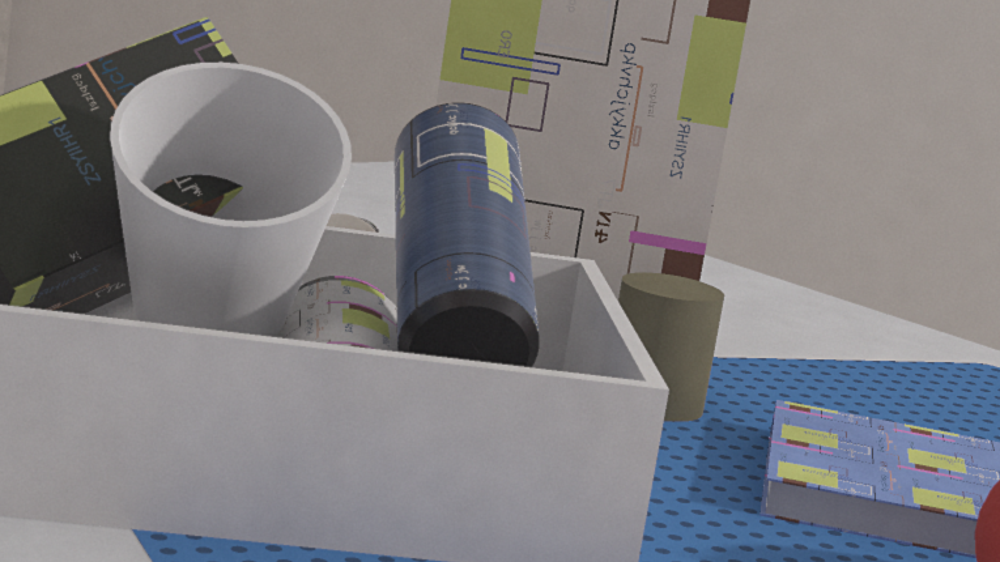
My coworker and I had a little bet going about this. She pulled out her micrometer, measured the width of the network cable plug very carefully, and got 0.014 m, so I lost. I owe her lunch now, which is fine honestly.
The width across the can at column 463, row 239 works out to 0.051 m.
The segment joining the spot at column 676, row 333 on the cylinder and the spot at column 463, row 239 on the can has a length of 0.208 m.
